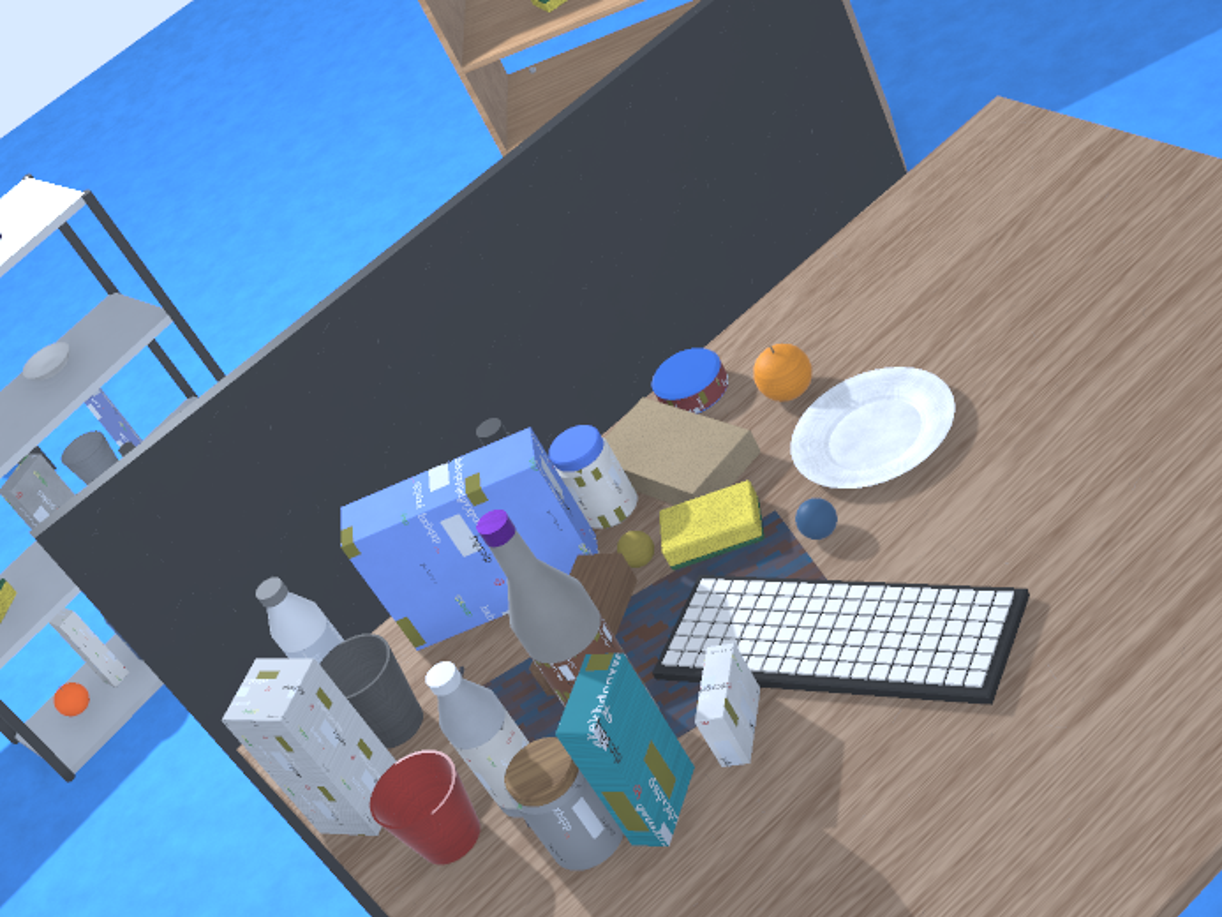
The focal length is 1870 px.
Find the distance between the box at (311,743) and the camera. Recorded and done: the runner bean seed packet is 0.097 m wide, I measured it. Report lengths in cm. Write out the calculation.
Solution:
Real size ≈ 10.0 cm
Opposite edges: (277, 781), (355, 713)
Apparent size = √((355 - 277)² + (781 - 713)²) = 103 px
Distance = focal length × real size / apparent size = 1870 × 10.0 / 103 = 181.6 cm
